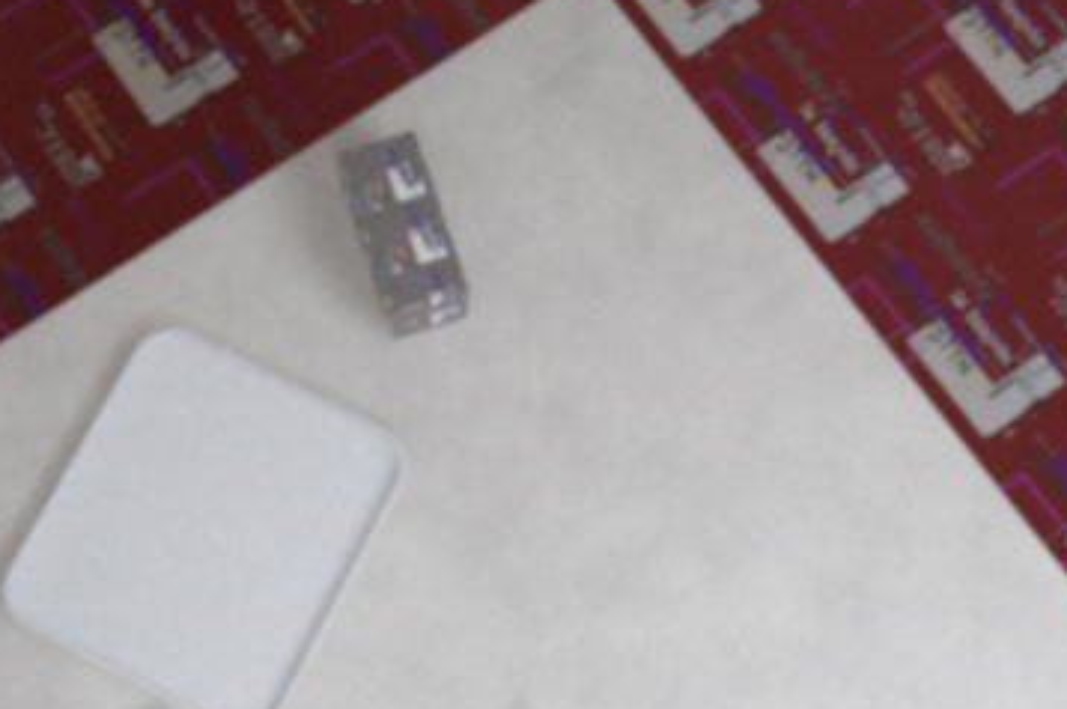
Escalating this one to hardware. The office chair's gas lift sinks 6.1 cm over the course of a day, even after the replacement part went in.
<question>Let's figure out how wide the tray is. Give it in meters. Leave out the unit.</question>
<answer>0.23</answer>
